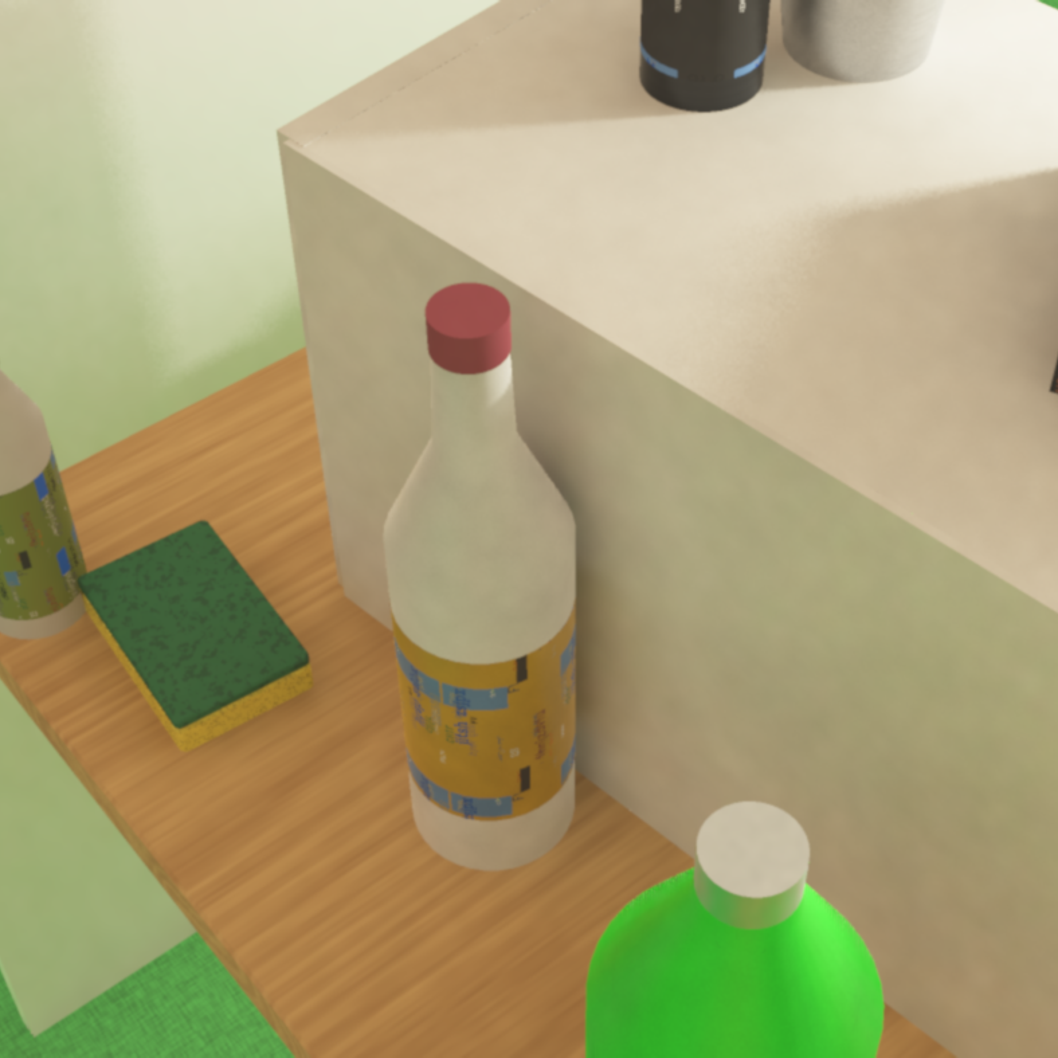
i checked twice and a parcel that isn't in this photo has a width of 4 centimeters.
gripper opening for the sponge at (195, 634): 8 centimeters.
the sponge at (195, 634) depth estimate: 92 centimeters.
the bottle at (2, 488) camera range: 87 centimeters.
